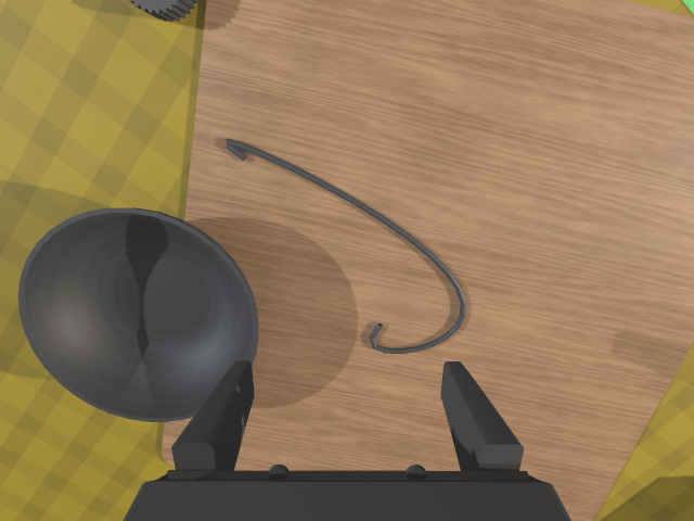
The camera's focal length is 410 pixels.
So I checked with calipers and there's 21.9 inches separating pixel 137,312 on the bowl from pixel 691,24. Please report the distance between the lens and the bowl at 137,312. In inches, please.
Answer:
16.5 inches
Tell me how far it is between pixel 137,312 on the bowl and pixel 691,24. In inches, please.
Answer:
21.9 inches
